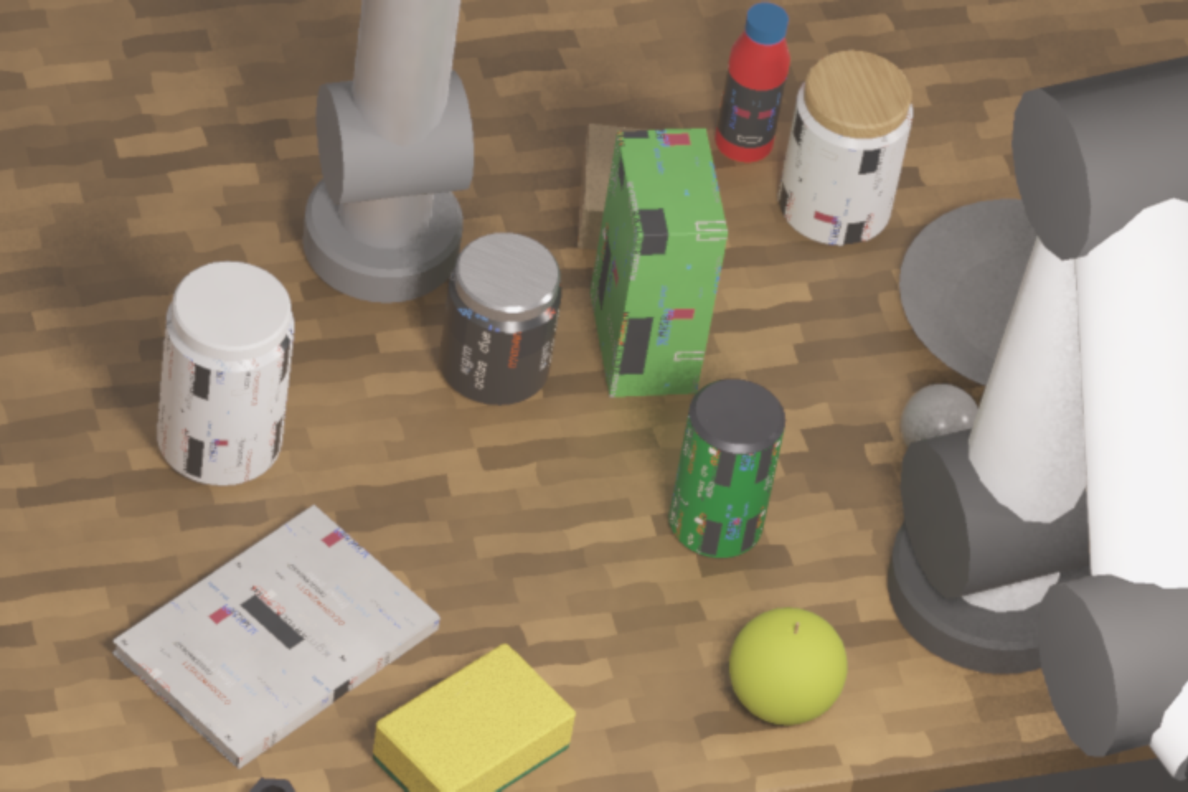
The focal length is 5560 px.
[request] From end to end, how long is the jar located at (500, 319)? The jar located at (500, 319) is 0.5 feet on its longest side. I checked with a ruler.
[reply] 0.5 feet
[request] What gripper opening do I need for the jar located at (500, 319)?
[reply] 0.3 feet
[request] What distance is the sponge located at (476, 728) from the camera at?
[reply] 15.2 feet
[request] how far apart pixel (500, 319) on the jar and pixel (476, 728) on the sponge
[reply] 1.3 feet
